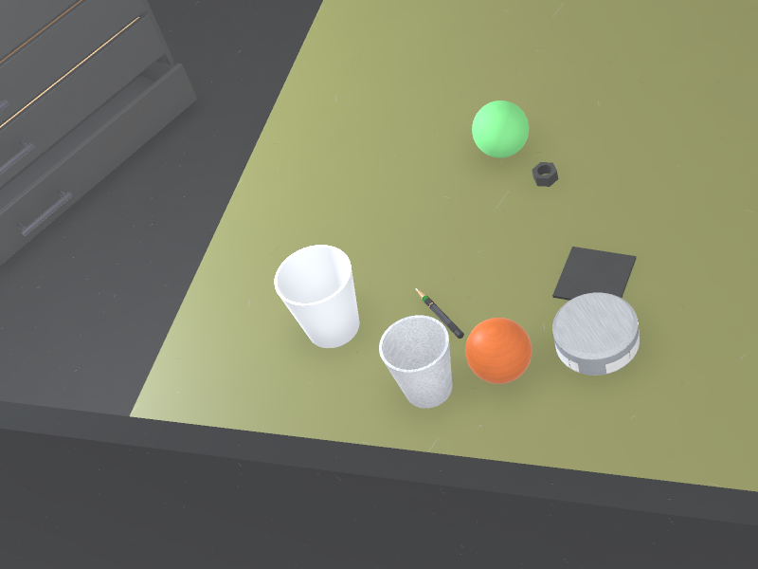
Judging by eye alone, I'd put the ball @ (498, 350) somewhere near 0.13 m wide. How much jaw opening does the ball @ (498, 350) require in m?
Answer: Approx. 0.07 metres
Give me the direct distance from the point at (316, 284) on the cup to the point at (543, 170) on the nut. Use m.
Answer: Approx. 0.3 metres
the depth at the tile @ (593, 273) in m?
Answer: Approx. 1.33 metres
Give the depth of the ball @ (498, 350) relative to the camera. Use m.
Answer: Approx. 1.22 metres
